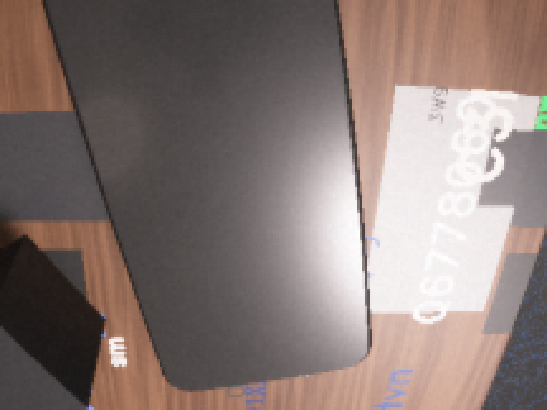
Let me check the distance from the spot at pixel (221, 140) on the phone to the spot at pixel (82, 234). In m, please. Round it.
0.06 metres
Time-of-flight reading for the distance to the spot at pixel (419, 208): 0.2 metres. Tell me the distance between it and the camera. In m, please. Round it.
0.2 metres
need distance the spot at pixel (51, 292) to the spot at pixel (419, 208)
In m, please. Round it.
0.12 metres
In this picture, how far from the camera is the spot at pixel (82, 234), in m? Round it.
0.19 metres
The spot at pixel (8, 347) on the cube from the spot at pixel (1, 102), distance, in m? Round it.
0.07 metres
